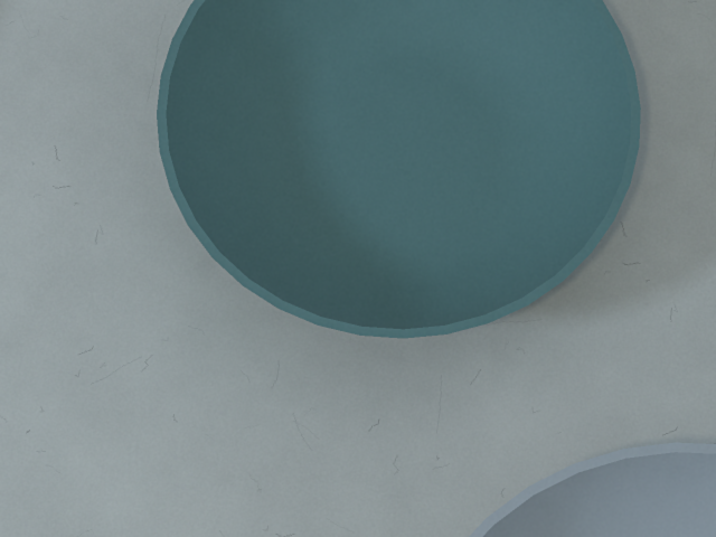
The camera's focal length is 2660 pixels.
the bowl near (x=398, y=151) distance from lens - 86.6 cm
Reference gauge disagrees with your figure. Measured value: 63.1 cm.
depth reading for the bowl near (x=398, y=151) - 63.1 cm
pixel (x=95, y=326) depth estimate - 61.8 cm
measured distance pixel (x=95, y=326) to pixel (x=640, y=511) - 13.4 cm
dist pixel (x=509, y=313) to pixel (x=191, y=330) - 7.7 cm
